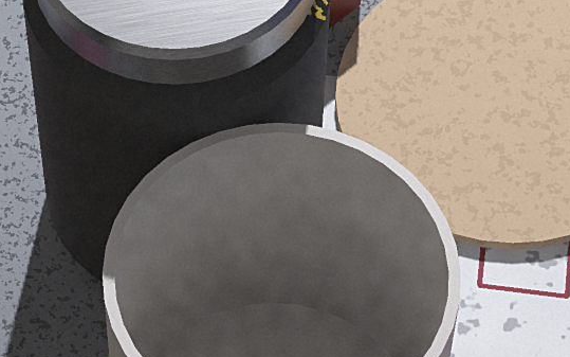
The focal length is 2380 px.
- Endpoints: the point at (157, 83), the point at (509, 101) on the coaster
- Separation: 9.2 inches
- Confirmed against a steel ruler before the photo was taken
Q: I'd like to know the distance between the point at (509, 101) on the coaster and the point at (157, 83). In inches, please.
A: 9.2 inches
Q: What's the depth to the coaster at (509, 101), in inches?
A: About 40.4 inches
